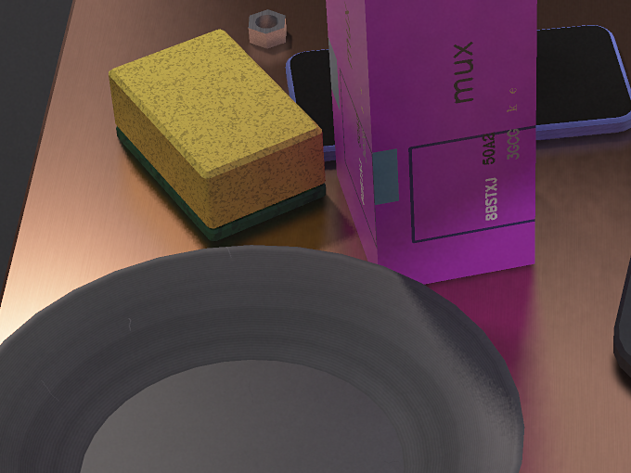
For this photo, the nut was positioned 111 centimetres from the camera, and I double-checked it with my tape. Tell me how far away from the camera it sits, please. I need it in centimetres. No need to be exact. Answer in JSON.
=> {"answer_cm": 111}
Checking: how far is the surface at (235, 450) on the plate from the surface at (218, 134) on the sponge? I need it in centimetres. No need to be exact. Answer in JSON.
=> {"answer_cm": 15}
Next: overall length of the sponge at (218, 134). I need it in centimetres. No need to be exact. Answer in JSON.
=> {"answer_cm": 9}
